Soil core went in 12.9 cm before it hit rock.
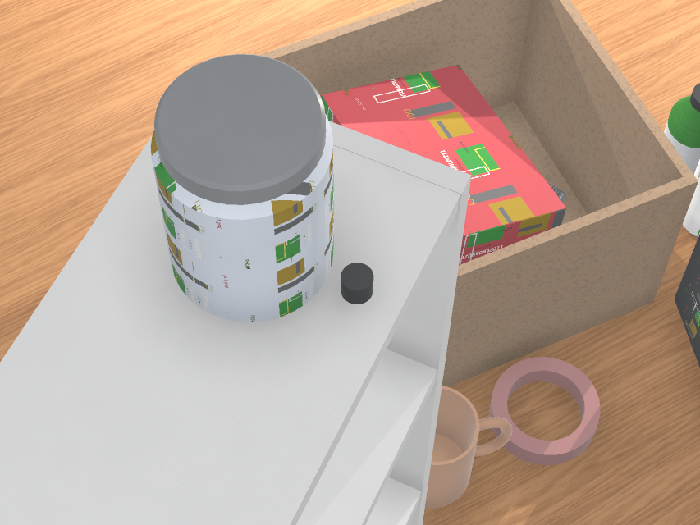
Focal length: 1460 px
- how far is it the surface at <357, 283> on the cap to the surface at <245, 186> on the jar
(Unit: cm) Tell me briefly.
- approx 12 cm
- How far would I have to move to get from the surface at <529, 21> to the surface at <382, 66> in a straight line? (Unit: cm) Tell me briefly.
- About 16.9 cm apart.
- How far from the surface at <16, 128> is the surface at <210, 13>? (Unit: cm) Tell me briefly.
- Just about 26.7 cm.
